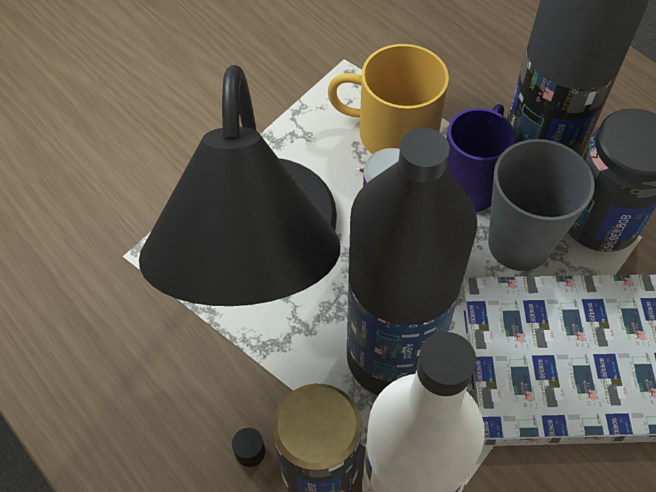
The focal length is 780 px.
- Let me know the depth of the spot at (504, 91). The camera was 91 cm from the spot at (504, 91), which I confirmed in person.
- 91 cm
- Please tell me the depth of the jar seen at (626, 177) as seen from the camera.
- around 68.8 cm
